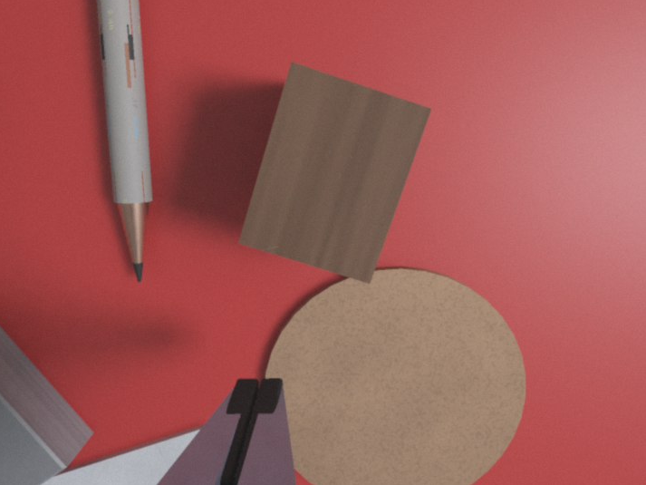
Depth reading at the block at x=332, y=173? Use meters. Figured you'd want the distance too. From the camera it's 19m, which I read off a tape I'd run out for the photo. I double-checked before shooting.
I think there's been a mix-up: it looks like 0.121m, not 19m.
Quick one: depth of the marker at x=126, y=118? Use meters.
0.149m
